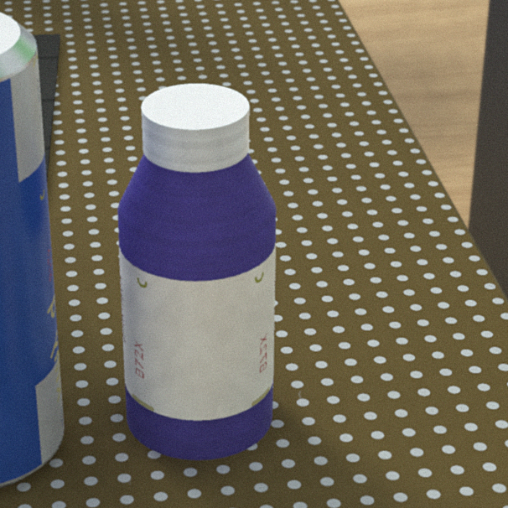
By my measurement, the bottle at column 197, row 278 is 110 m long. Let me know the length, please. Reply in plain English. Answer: 110 m can't be right. It looks like about 113 millimeters.
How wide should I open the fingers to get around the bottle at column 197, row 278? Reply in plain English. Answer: Approximately 45 millimeters.
